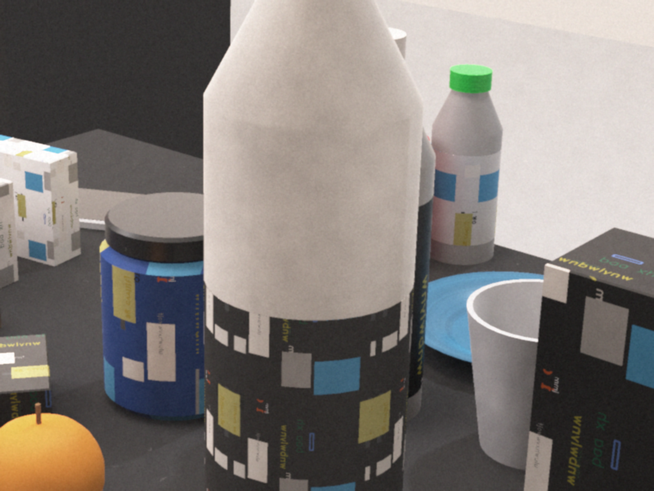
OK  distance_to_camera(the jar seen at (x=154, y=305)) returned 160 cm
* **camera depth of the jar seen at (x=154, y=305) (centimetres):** 160
